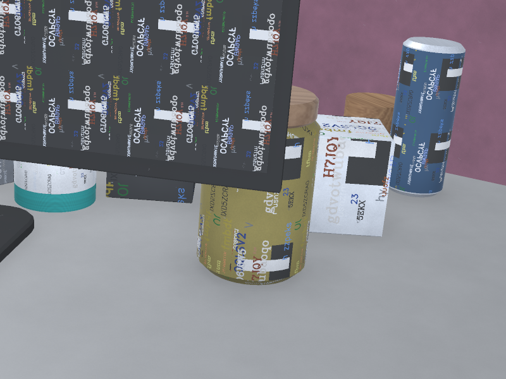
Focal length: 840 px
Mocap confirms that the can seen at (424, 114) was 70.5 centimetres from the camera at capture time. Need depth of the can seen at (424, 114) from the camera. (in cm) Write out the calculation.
Distance ≈ 70.5 cm (given)
Answer: 70.5 cm
